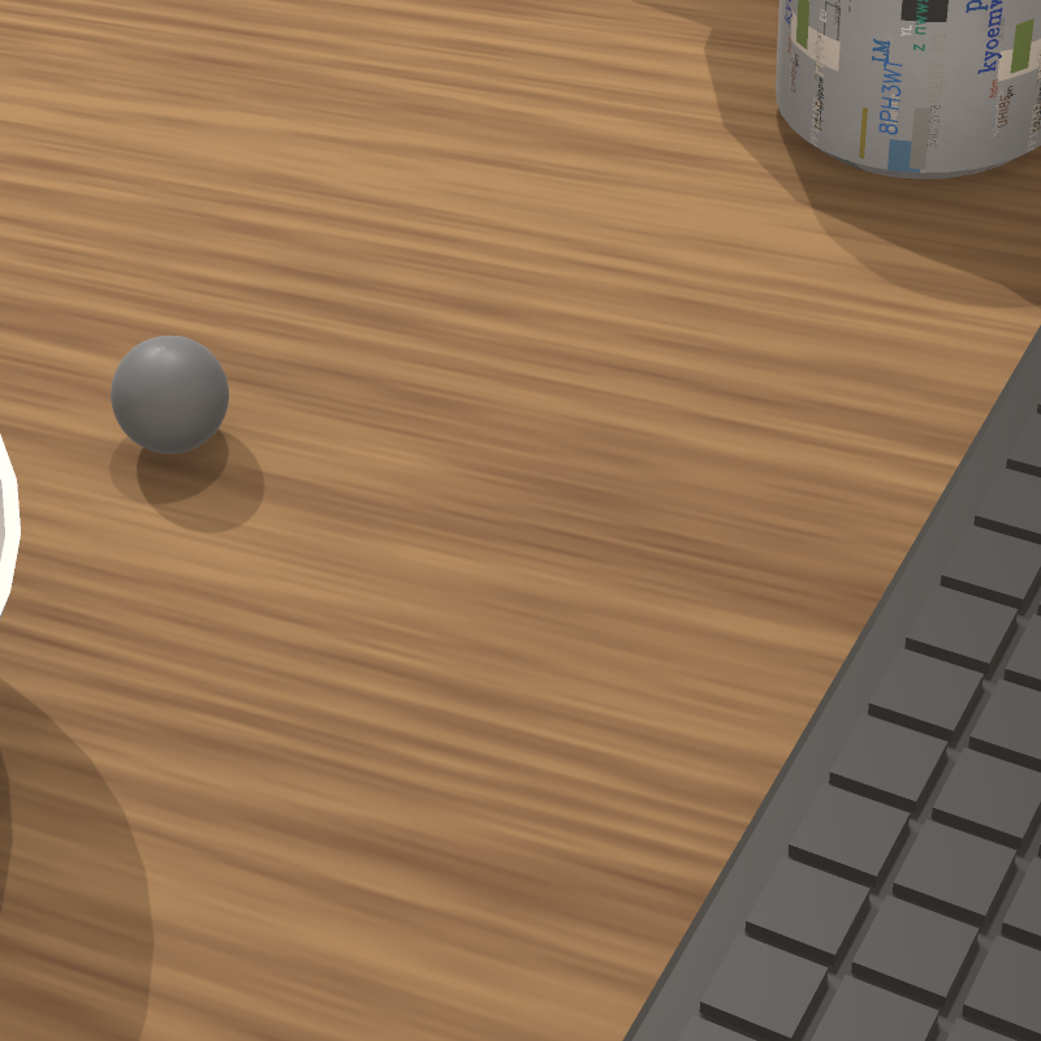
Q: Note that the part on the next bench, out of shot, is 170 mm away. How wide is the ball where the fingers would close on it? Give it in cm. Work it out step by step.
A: Distance: about 53.7 cm
Edge pixels: (111, 394), (228, 394)
Size in pixels = 228 - 111 = 117 px
Focal length: about 2410 px
True size = distance * size in pixels / focal length = 53.7 * 117 / 2410 = 2.6 cm
